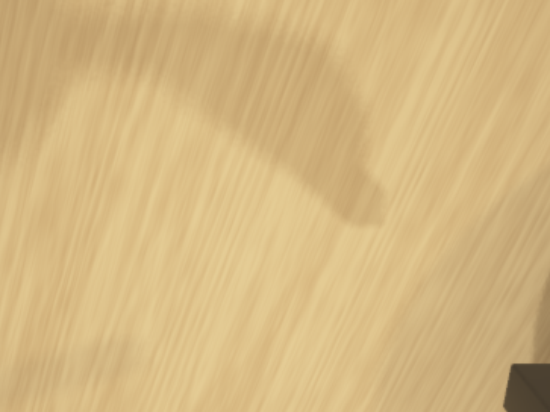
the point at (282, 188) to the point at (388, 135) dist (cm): 3.2
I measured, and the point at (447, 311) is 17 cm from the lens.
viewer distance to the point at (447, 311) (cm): 17
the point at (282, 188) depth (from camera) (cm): 15.7
